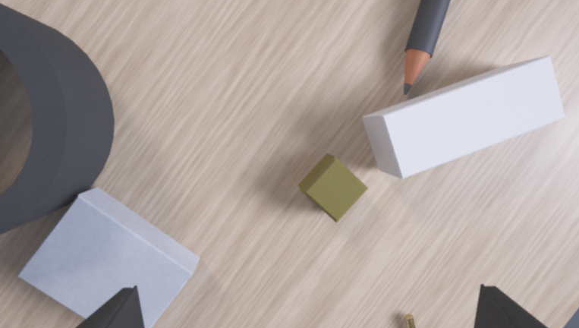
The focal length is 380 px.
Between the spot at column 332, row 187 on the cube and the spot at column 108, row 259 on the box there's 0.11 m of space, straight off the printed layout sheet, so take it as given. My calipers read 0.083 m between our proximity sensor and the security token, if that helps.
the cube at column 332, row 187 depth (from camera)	0.182 m
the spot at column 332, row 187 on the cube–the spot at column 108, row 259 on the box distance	0.11 m
